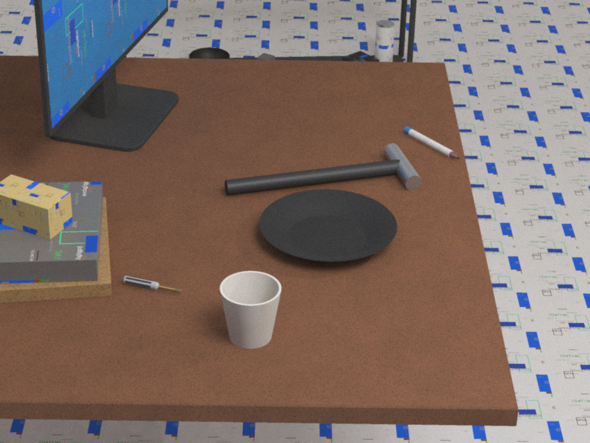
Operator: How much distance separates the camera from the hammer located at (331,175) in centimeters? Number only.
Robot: 224
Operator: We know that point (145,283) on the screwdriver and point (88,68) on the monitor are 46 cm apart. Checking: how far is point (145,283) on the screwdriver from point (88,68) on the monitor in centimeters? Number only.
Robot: 46
